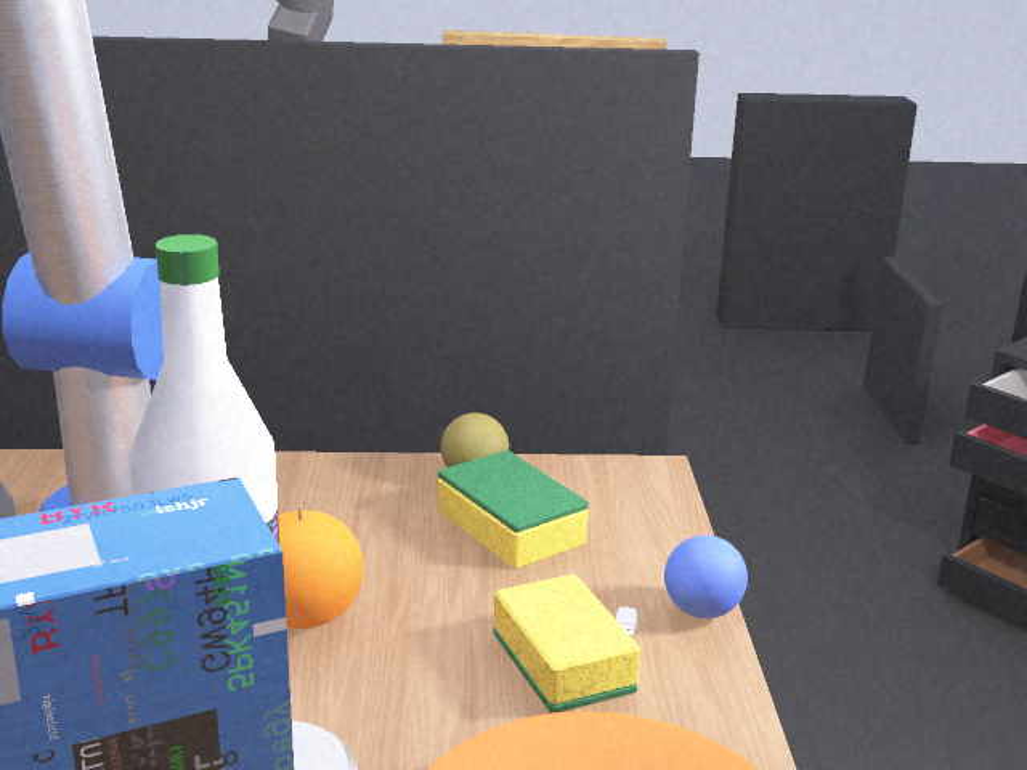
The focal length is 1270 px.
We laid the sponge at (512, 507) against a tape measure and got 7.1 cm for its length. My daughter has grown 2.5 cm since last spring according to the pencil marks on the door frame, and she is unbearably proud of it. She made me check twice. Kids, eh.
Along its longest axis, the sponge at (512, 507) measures 7.1 cm.
